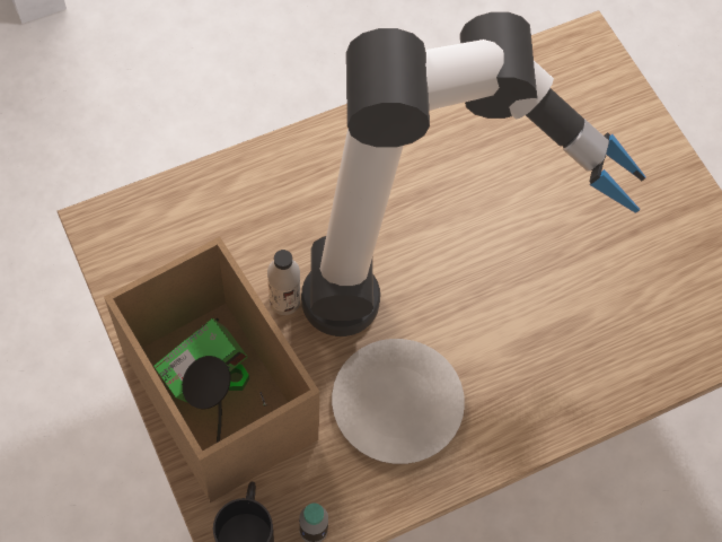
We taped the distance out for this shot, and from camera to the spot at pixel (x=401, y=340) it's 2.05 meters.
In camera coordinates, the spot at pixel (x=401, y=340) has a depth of 2.05 meters.
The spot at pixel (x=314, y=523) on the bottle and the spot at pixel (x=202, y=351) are 0.33 meters apart.
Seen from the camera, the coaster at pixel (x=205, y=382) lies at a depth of 1.92 meters.
